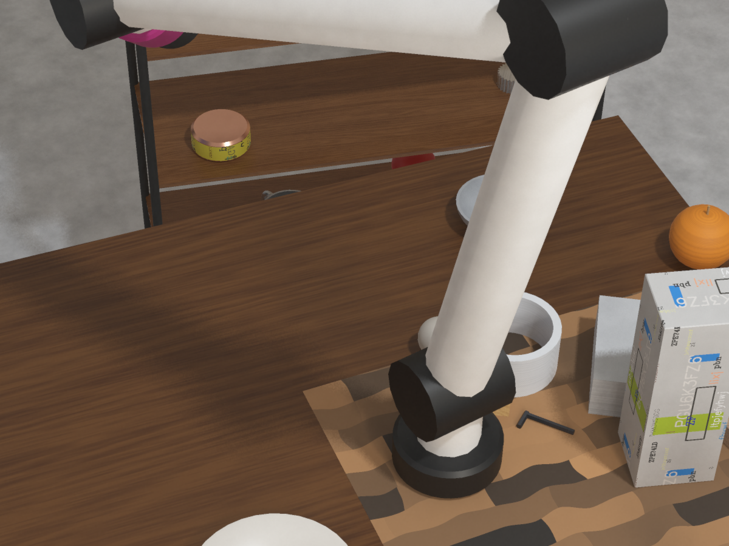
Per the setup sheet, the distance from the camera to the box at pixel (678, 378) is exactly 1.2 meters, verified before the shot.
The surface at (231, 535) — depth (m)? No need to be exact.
1.2 meters.

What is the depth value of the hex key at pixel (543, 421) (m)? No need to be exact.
1.3 meters from the camera.

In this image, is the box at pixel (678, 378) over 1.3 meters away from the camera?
No.

